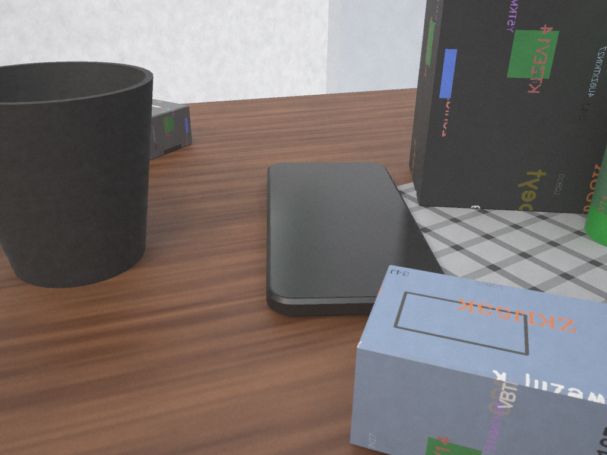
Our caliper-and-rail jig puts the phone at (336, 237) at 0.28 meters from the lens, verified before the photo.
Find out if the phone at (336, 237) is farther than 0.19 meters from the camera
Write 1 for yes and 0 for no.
1
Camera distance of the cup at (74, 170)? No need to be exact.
0.22 meters
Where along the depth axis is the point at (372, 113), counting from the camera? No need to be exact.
0.54 meters
